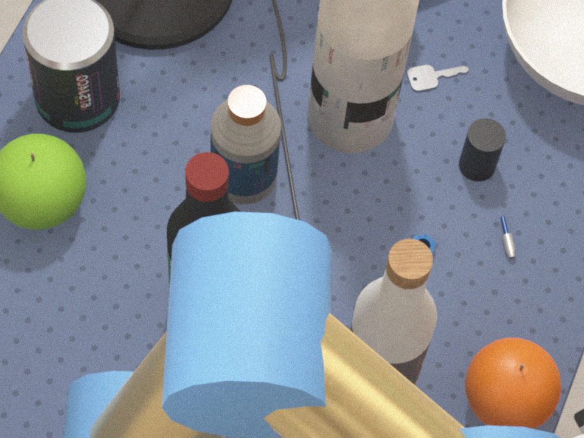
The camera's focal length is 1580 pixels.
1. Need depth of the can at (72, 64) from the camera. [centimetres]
126.3 centimetres
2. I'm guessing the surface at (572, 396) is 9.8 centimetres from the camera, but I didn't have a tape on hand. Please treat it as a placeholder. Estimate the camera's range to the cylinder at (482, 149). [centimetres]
131.1 centimetres
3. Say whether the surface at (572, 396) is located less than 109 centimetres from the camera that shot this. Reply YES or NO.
NO
